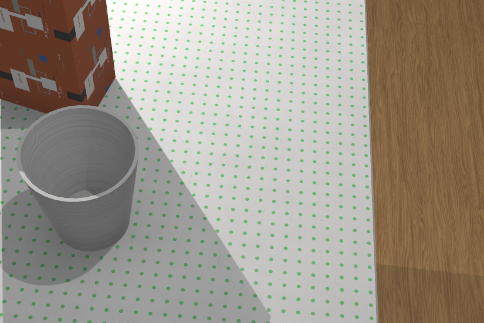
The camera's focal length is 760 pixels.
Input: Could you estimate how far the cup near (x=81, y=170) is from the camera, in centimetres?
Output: 64.3
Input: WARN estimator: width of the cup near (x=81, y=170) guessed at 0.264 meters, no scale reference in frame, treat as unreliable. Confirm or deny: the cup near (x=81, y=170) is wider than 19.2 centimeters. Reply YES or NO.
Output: NO.
